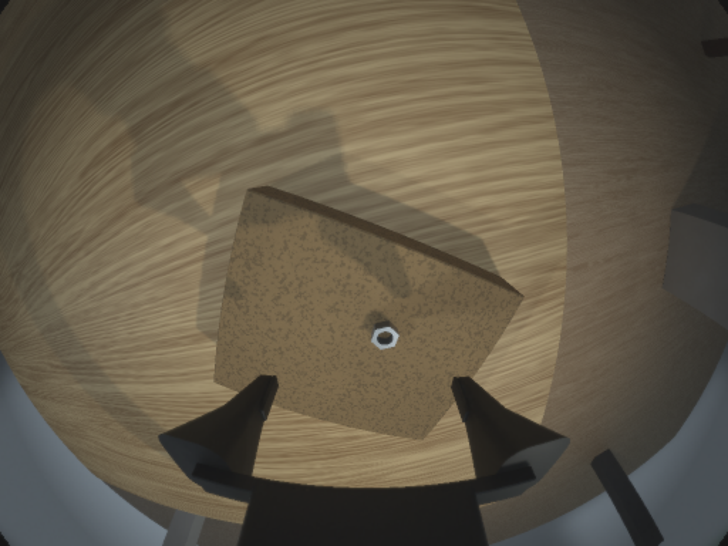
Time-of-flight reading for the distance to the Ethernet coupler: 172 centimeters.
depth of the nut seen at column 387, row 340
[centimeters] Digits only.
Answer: 14
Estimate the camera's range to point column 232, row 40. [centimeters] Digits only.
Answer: 12
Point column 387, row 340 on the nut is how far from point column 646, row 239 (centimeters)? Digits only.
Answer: 141
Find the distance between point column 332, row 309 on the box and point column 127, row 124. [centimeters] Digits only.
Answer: 20
